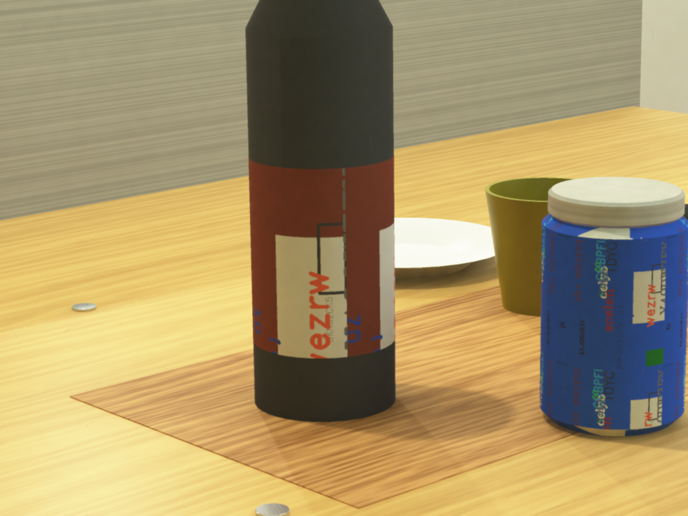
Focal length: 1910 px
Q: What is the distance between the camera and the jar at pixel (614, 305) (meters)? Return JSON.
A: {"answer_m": 1.09}
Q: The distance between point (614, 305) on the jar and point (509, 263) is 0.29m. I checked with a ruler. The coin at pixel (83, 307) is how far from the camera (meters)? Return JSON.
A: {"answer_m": 1.45}
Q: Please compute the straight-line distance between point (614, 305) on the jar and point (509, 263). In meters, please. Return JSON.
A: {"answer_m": 0.29}
